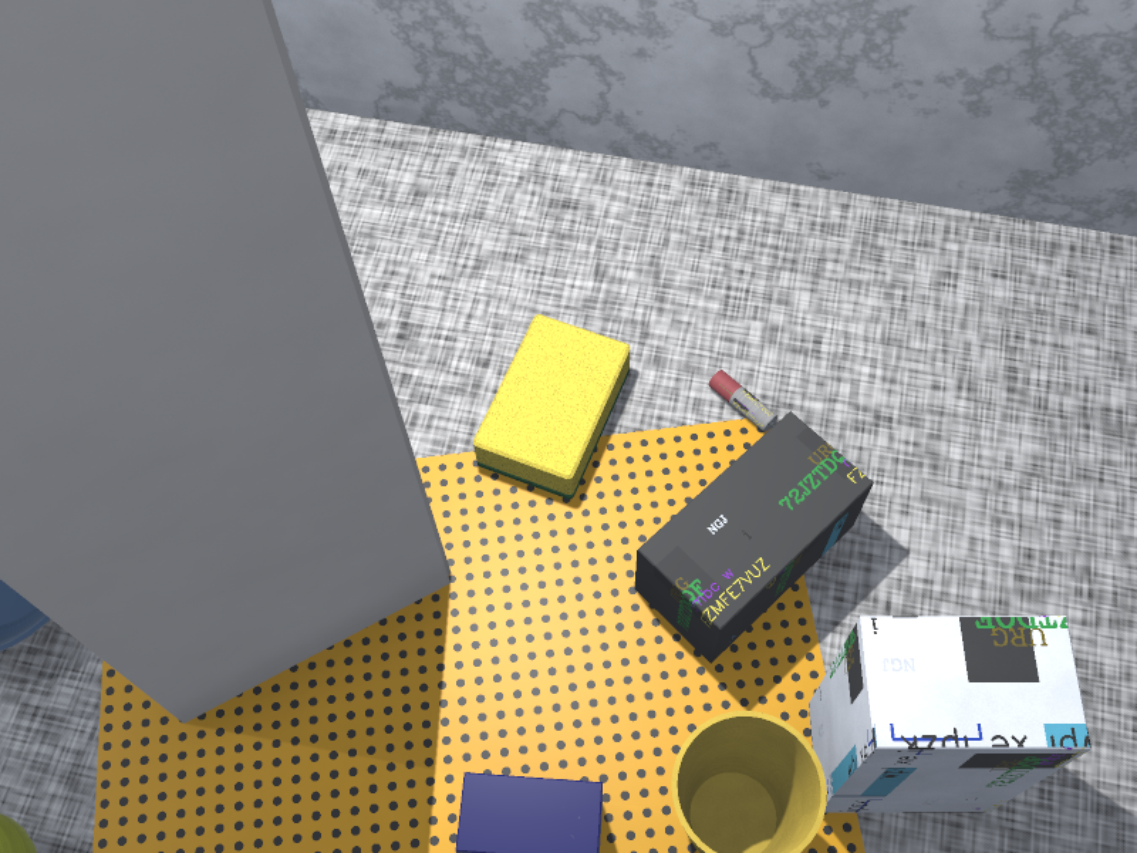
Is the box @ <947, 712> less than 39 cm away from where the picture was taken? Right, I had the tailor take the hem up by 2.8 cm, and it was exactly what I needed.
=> no
